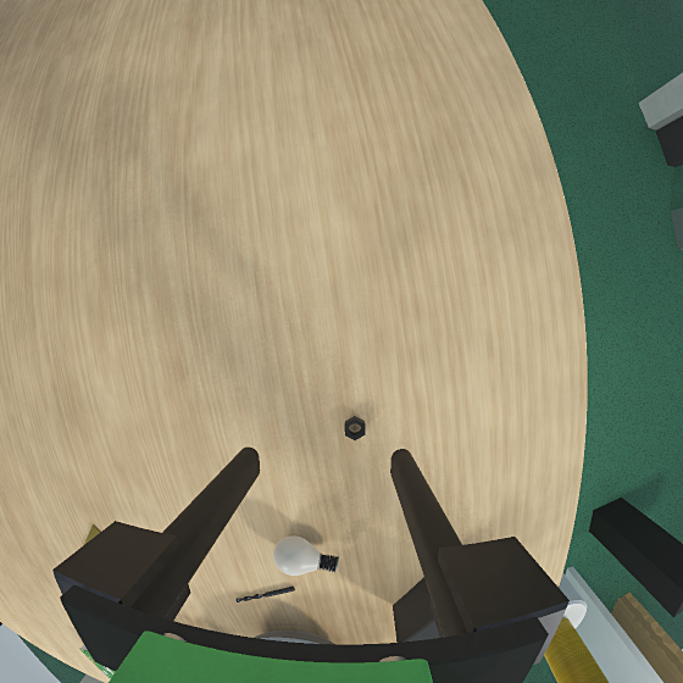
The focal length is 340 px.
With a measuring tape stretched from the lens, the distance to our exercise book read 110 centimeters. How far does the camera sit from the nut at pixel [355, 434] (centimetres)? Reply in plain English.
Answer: Estimated at 20.9 centimeters.
